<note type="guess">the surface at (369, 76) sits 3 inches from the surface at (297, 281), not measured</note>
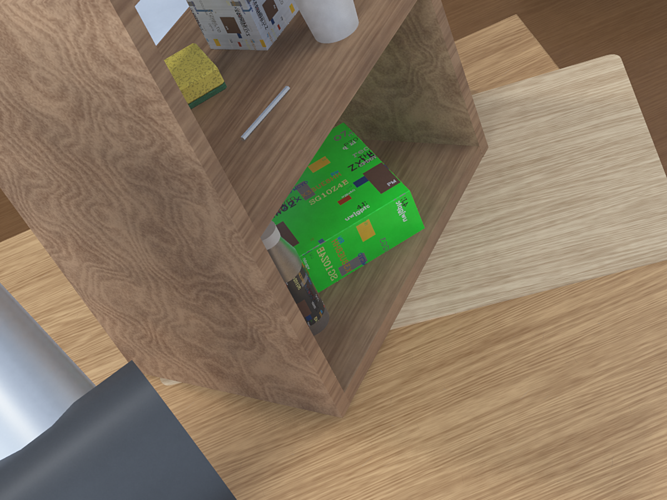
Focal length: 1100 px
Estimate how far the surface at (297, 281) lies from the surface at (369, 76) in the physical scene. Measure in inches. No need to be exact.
Just about 12 inches.

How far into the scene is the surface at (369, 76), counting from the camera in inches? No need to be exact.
Depth: 50 inches.

